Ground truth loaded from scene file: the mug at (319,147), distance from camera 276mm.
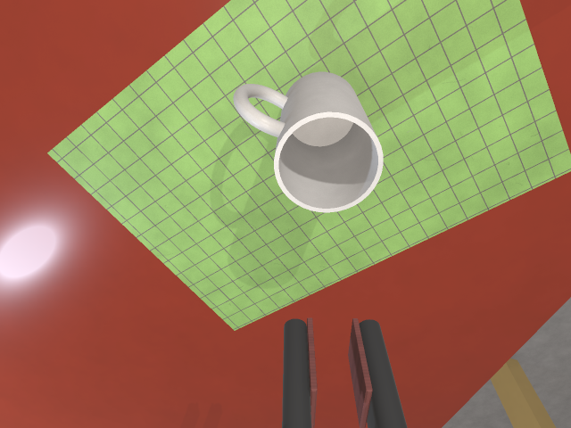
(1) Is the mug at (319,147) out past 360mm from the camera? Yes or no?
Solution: No.
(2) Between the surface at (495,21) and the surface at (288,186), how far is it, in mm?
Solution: 169
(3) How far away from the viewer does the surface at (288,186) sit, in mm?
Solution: 201
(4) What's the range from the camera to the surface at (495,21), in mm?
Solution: 235
